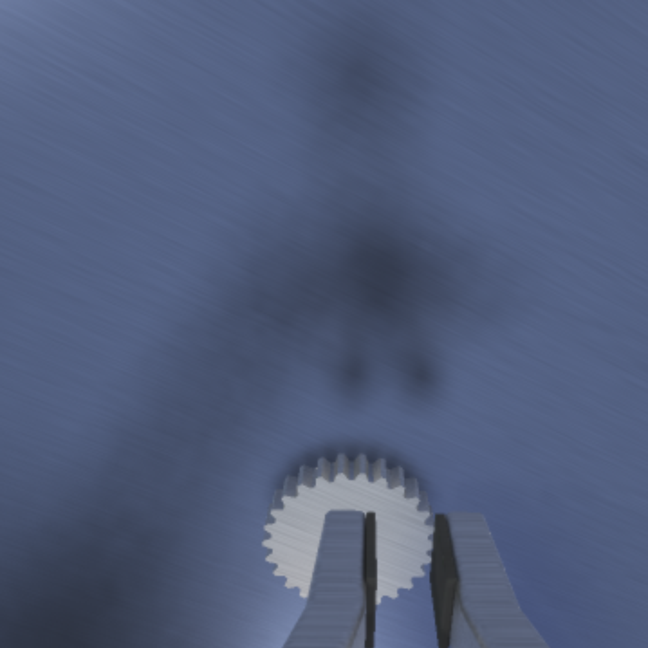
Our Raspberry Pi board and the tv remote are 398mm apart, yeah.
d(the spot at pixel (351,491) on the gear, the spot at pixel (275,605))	55mm.
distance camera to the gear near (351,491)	149mm.
